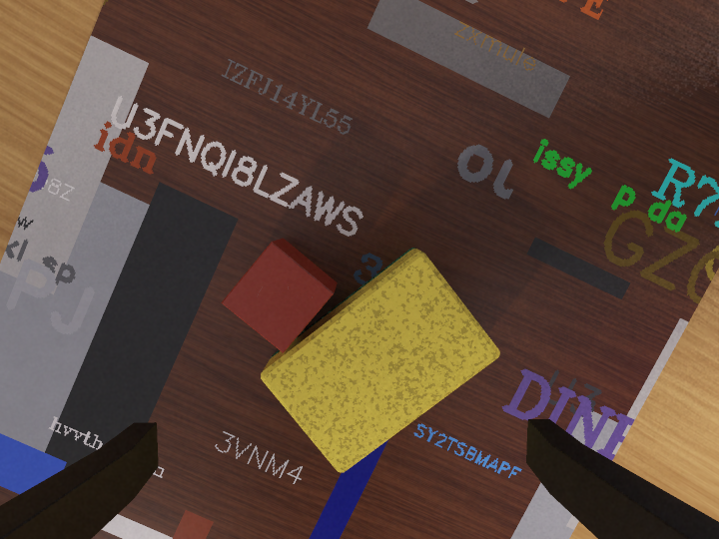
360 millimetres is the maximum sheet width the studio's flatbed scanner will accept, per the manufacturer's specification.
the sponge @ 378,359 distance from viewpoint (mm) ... 211
